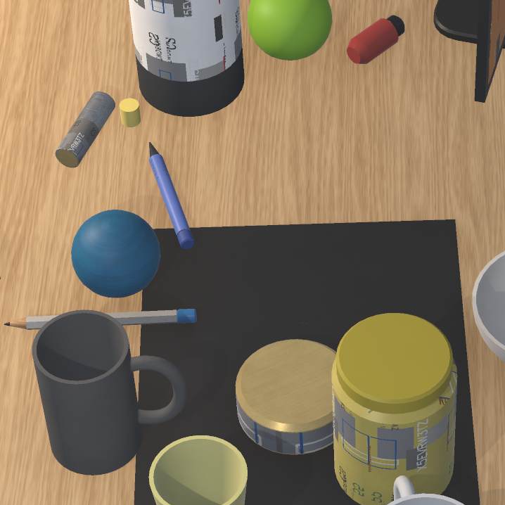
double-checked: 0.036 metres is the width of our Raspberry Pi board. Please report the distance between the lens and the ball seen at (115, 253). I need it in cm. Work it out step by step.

Physical size ≈ 6.6 cm
Edge pixels: (71, 253), (160, 253)
Size in the image = 160 - 71 = 89 px
Focal length ≈ 2150 px
Distance from the camera = focal length · physical size / size in the image = 2150 · 6.6 / 89 = 159.4 cm
